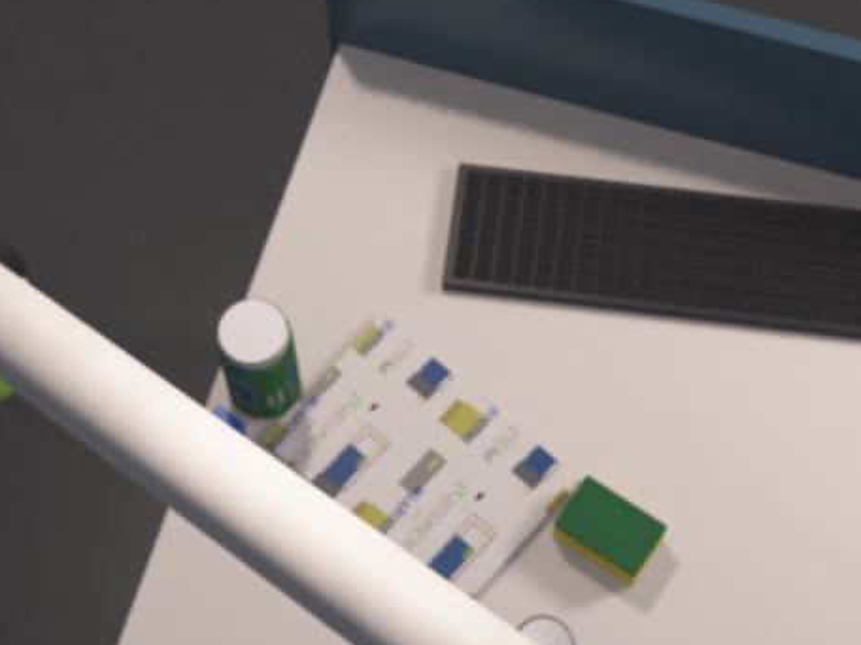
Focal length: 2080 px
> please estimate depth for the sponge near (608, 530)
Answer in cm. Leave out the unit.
182
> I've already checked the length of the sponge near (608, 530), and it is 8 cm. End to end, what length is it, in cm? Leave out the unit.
8
